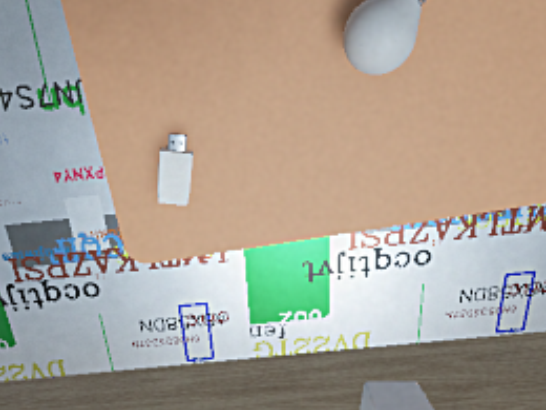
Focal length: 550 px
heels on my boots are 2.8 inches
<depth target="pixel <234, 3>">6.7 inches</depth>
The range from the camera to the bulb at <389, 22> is 6.2 inches.
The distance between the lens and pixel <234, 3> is 6.7 inches.
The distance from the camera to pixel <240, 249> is 7.6 inches.
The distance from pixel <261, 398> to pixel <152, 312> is 9.1 inches.
